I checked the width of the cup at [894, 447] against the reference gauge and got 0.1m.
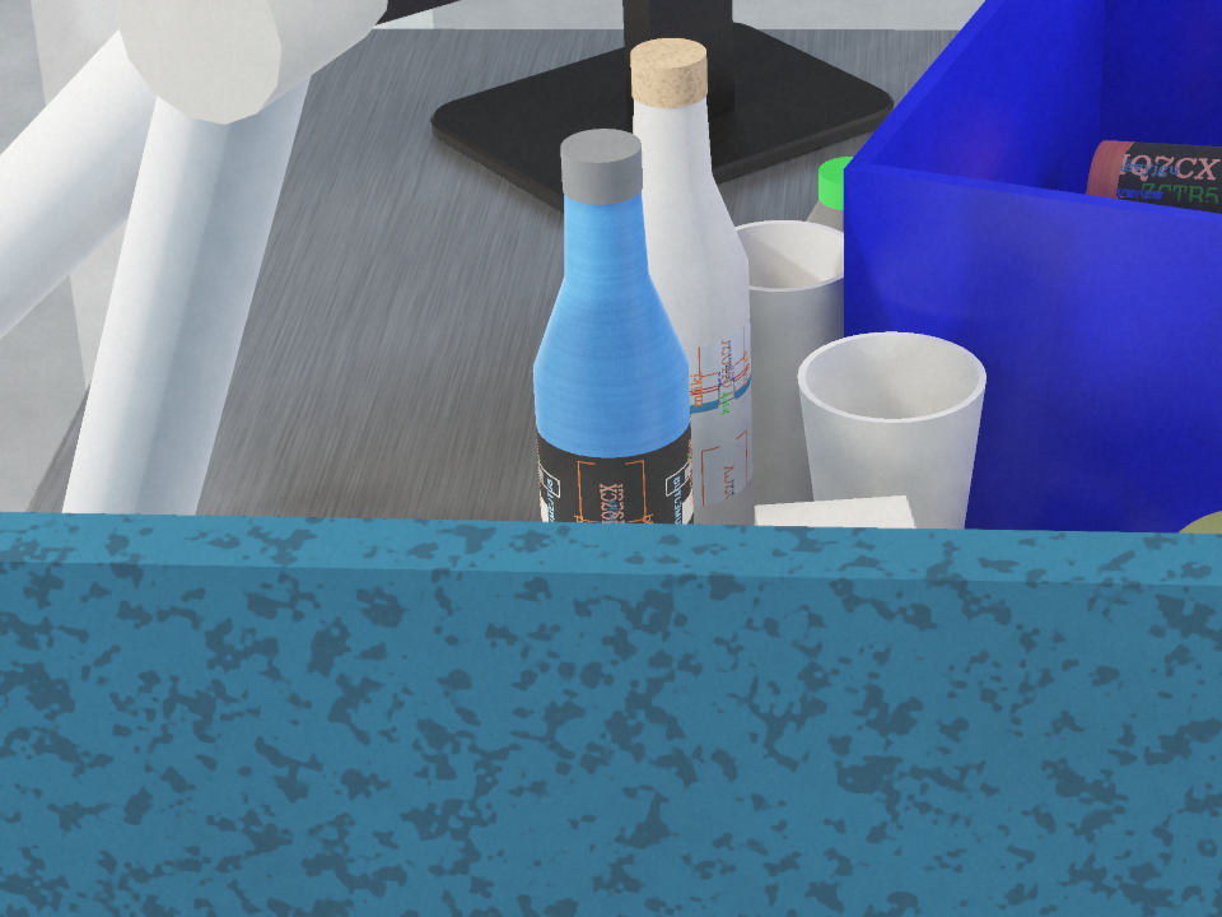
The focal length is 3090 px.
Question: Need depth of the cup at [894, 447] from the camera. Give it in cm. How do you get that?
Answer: Real size: about 10.0 cm (from the question)
Edge pixels: (802, 413), (976, 439)
Size in the image = sqrt((976 - 802)^2 + (439 - 413)^2) = 176 px
Depth = focal length * real size / size in the image = 3090 * 10.0 / 176 = 175.6 cm
